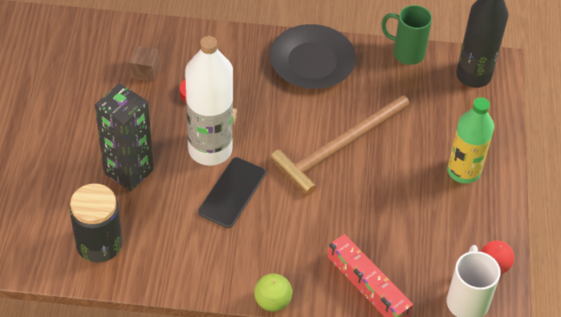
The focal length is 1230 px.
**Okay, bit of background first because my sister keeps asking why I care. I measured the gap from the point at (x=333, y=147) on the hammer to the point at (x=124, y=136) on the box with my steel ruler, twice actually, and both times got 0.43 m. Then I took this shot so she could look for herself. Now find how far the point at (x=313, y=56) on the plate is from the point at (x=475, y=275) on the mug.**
about 0.62 m

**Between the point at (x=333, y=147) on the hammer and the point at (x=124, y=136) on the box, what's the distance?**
0.43 m

